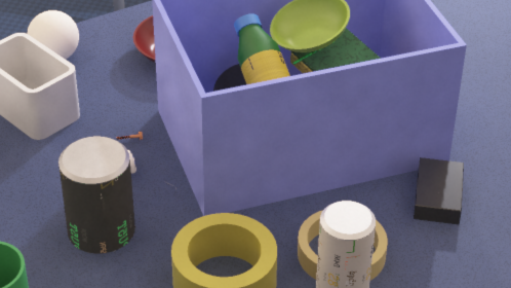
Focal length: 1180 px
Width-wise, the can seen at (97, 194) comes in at 0.07 m.
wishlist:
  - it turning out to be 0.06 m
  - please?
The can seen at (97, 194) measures 0.07 m across.
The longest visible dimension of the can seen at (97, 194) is 0.13 m.
